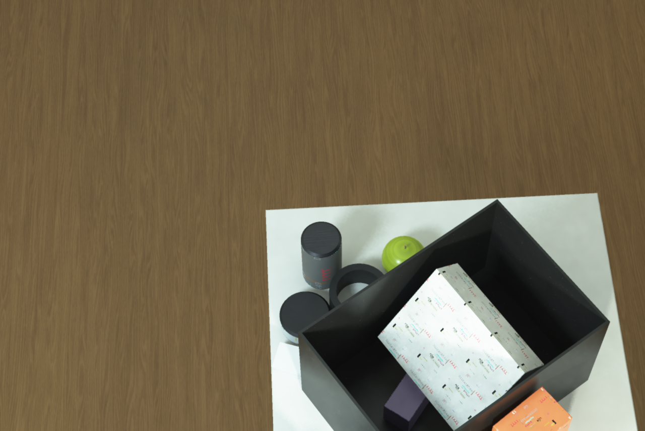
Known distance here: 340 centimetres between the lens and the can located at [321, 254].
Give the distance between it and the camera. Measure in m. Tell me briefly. 3.4 meters.
